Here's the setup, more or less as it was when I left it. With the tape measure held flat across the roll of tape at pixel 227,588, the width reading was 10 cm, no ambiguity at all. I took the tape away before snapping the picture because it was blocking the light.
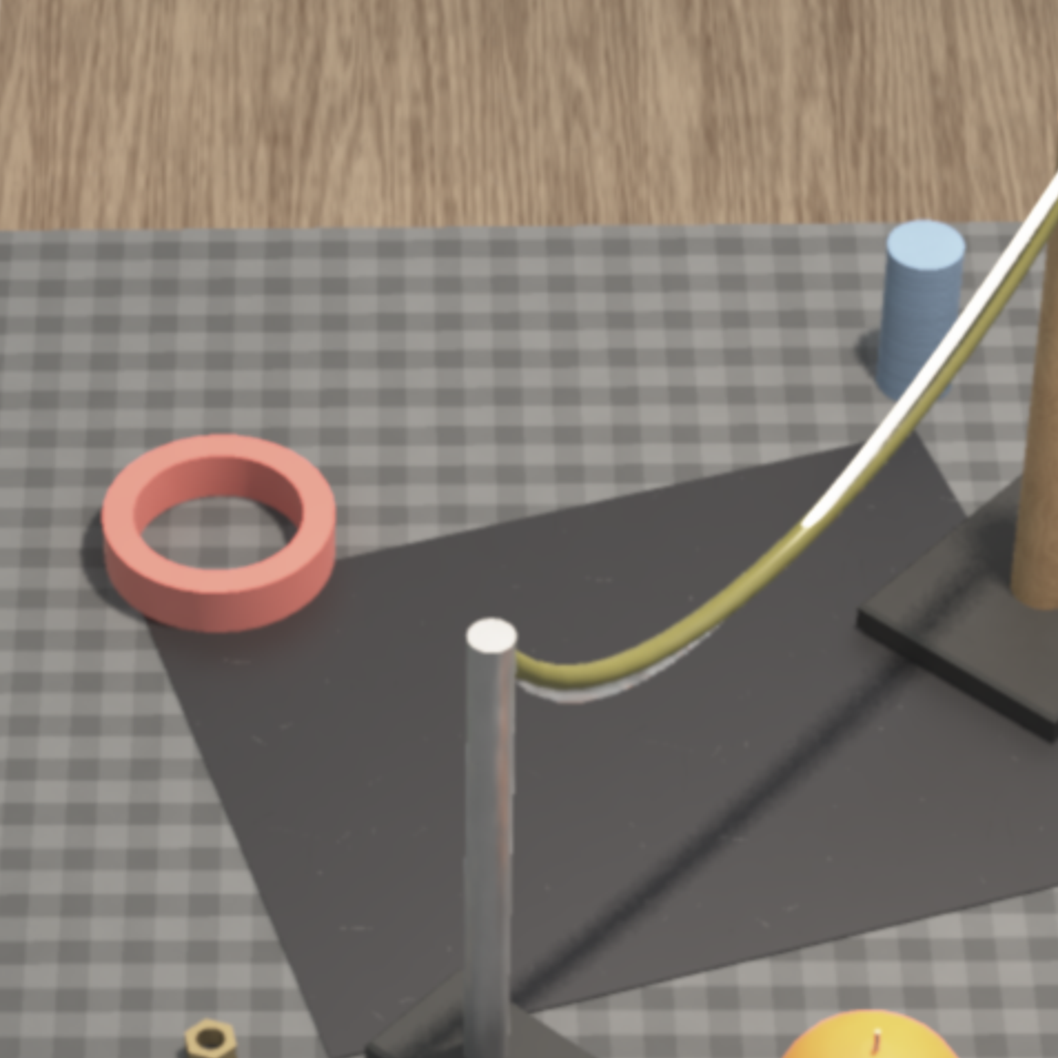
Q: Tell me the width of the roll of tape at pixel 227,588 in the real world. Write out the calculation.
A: Physical size ≈ 10.0 cm (from the question)
No estimate is needed, so the answer is 10.0 cm.
